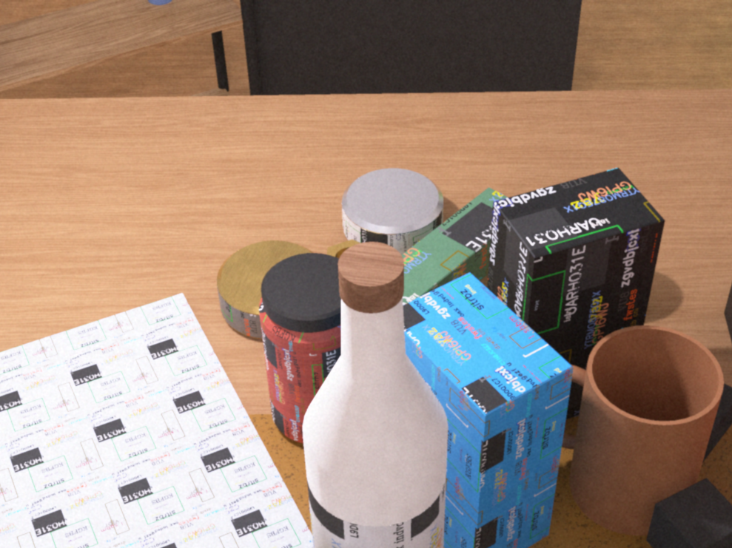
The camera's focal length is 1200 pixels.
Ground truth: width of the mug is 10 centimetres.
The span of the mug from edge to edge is 10 centimetres.
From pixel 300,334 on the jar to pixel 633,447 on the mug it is 27.4 centimetres.
